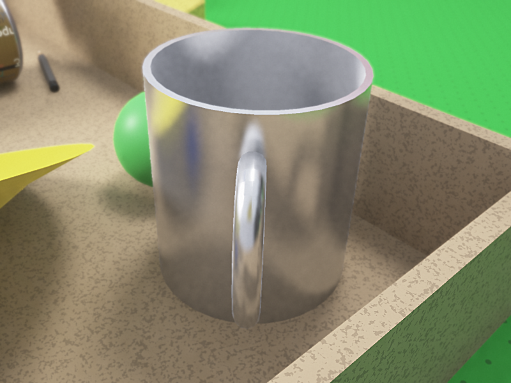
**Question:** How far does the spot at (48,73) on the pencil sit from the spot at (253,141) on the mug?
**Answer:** I get 12.3 inches.

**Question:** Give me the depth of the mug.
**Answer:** 7.4 inches, roughly.

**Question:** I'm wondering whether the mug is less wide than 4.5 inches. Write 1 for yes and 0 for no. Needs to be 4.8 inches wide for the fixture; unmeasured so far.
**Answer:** 1.

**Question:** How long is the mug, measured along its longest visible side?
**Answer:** Around 5.3 inches long.

